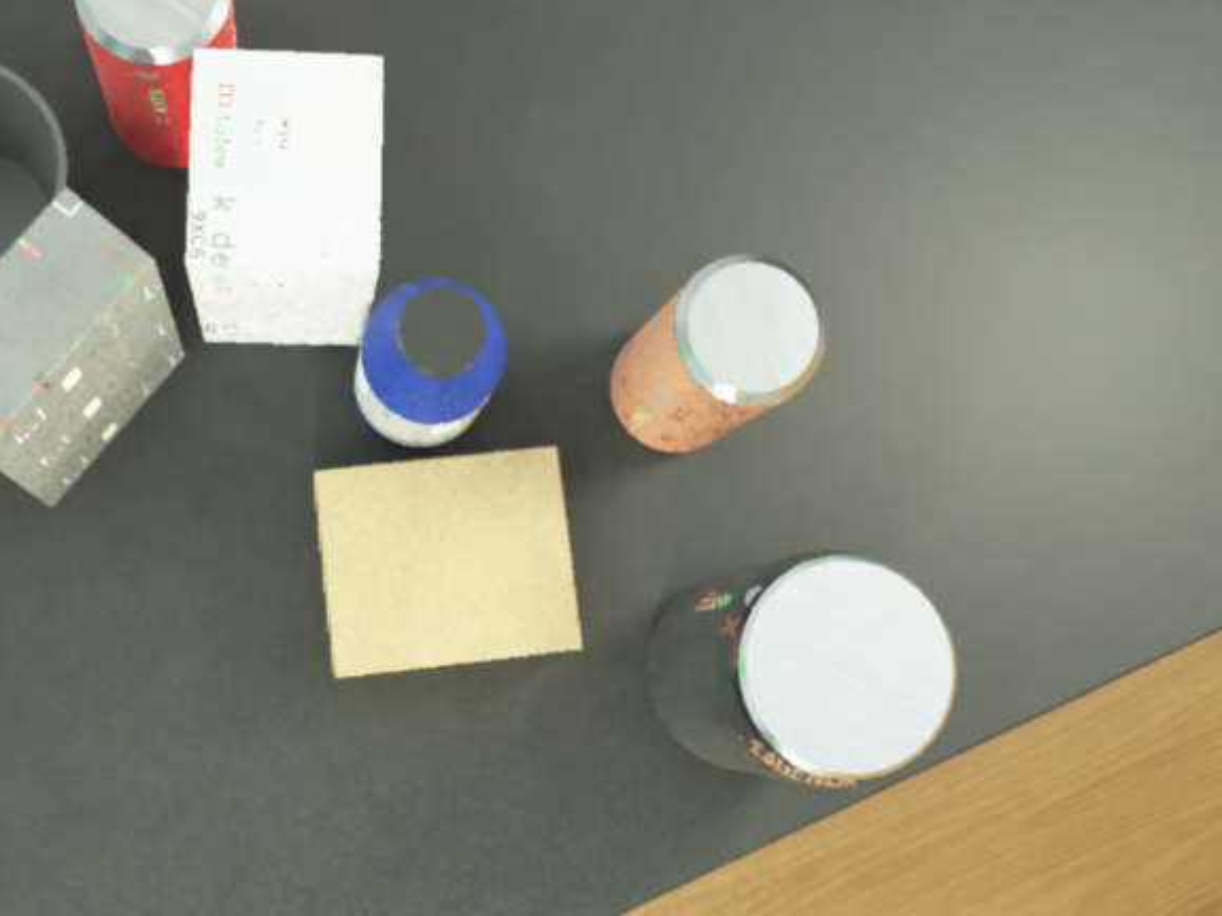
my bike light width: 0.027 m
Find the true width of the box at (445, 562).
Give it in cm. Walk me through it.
Depth ≈ 69.8 cm
Edges: (324, 574), (569, 547)
Span in pixels = √((569 − 324)² + (574 − 547)²) = 246 px
Focal length ≈ 1820 px
Physical span = depth × span in pixels ÷ focal length = 69.8 × 246 ÷ 1820 = 9.4 cm
